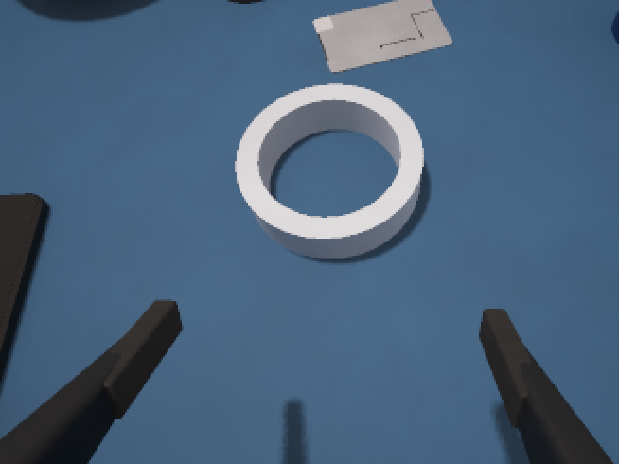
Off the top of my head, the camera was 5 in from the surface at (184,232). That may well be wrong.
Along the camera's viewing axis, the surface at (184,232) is 10 in out.
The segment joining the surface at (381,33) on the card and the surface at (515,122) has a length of 5 in.
